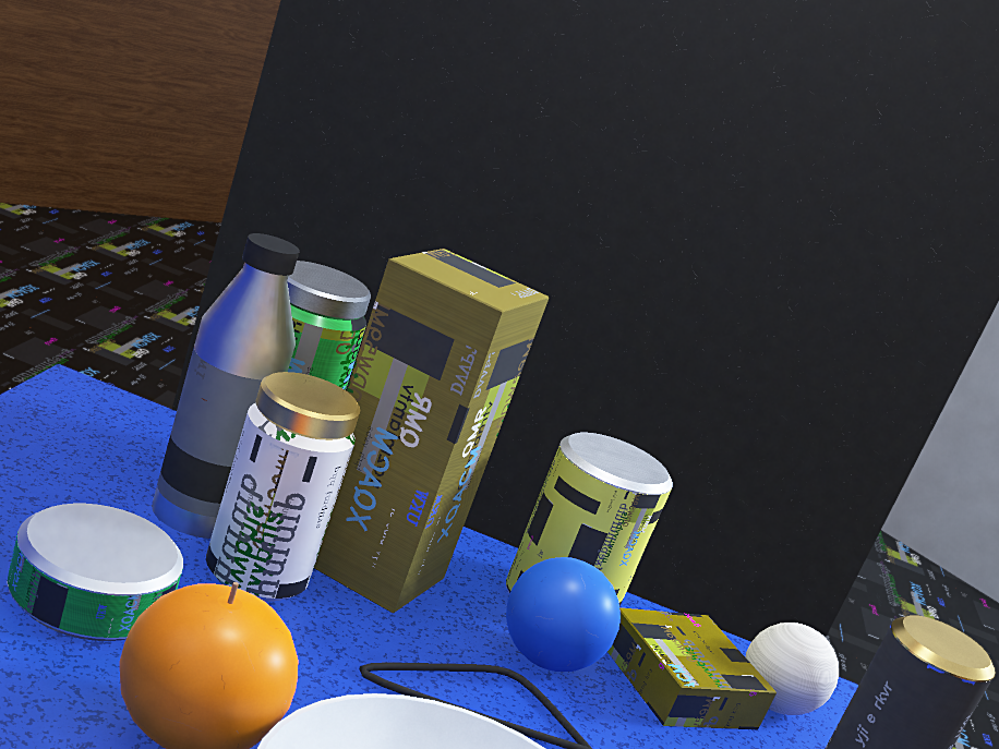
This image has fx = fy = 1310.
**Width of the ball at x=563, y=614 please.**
65 mm.

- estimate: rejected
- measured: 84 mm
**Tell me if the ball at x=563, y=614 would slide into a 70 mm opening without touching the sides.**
No.

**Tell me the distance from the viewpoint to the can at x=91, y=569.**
837 mm.

